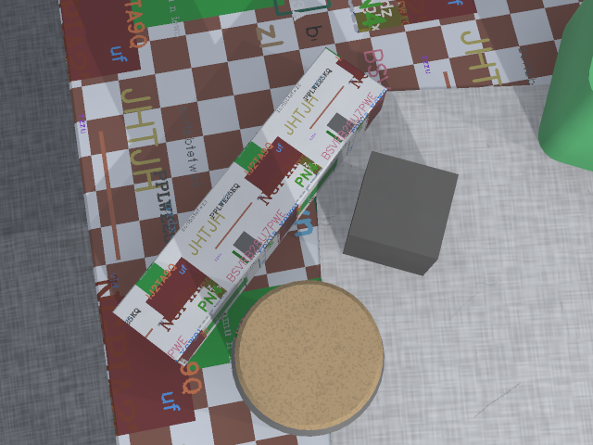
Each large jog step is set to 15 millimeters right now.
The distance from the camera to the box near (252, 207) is 444 millimeters.
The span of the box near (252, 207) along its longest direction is 192 millimeters.
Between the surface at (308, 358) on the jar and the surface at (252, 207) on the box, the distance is 136 millimeters.
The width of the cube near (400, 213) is 48 millimeters.
